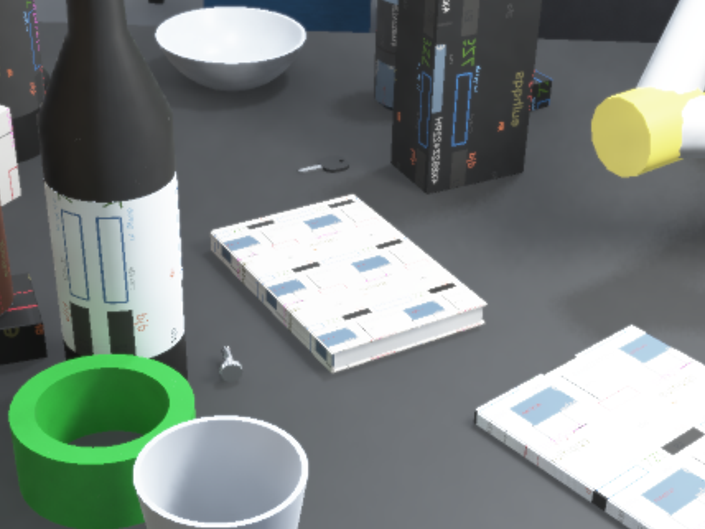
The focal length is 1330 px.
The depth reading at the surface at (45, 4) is 3433 mm.
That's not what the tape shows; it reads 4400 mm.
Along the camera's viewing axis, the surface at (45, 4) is 4400 mm out.
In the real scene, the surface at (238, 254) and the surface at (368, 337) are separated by 179 mm, point to point.
